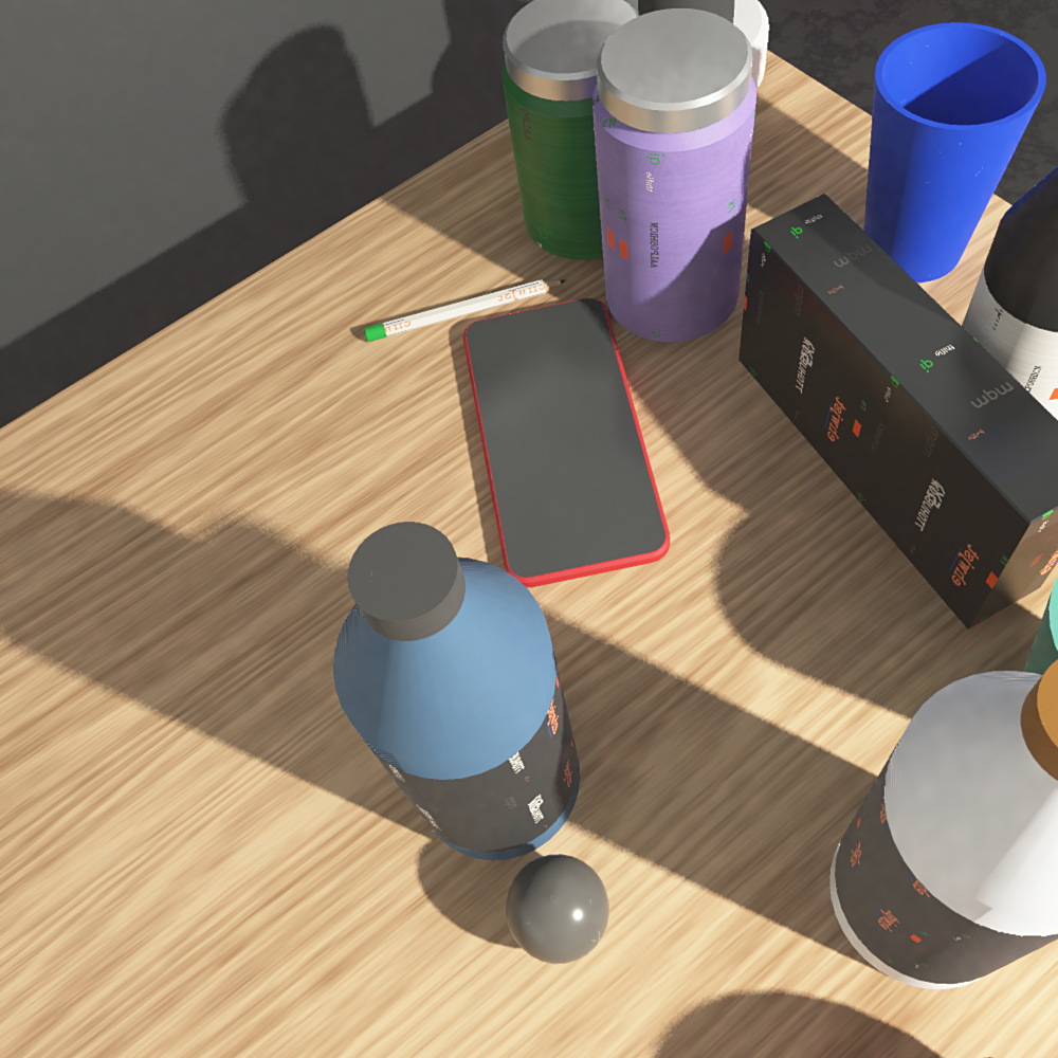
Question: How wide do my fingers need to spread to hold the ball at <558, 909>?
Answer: 37 millimetres.

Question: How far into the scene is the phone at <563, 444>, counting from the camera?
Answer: 515 millimetres.

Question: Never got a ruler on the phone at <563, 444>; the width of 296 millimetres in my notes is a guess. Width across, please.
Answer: 76 millimetres.

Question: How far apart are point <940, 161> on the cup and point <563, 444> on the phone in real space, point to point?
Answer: 211 millimetres.

